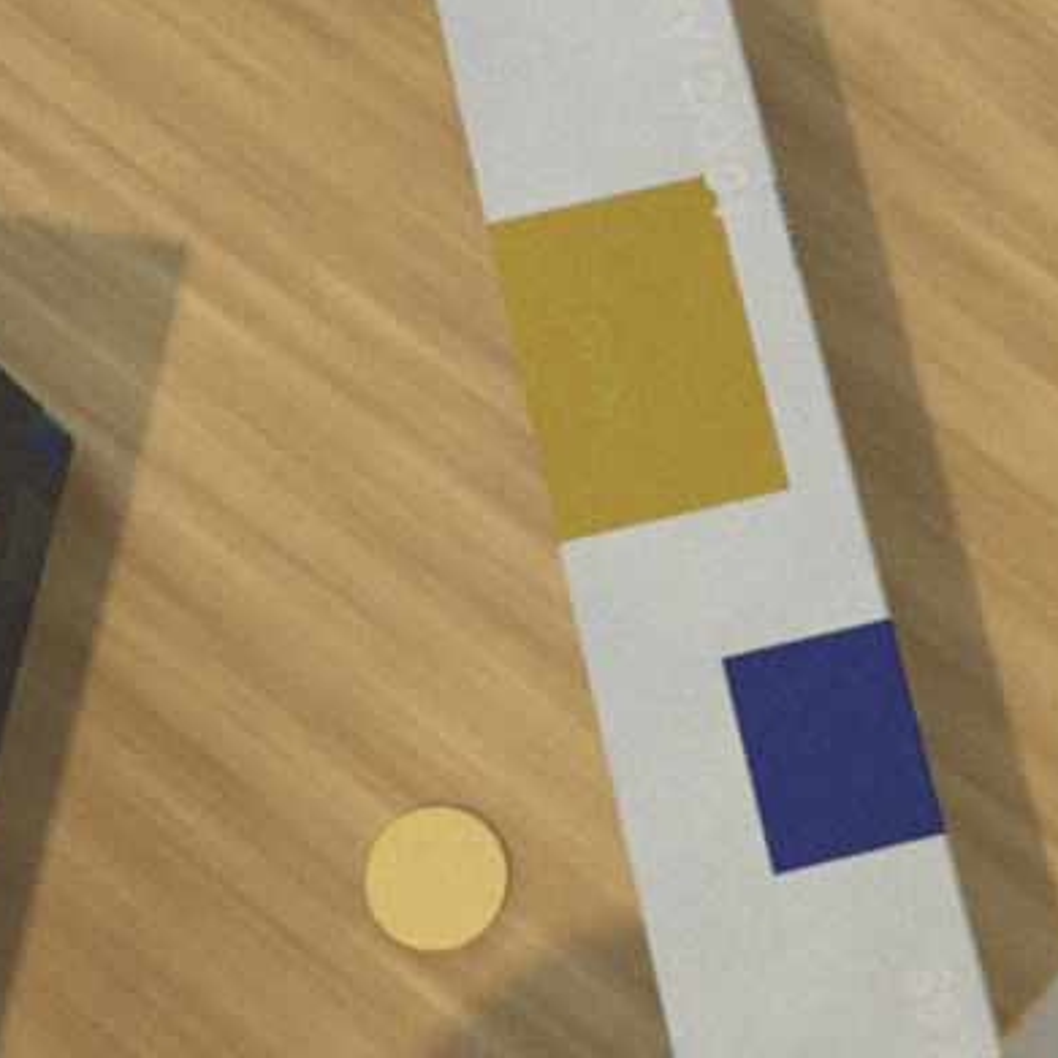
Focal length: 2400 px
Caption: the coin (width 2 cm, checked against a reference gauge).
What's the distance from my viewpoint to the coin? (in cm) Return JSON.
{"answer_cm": 34.7}
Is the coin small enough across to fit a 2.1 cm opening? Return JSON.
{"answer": true}
